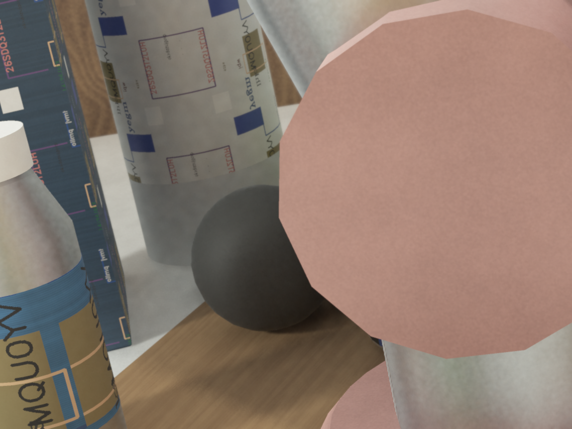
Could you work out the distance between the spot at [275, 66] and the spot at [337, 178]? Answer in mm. 646 mm
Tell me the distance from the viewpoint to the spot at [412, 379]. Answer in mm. 329 mm
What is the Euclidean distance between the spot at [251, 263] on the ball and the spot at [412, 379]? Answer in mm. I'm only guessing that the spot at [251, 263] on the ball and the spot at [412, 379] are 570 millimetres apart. 165 mm
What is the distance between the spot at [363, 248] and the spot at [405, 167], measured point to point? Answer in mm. 21 mm
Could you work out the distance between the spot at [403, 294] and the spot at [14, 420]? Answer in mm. 174 mm
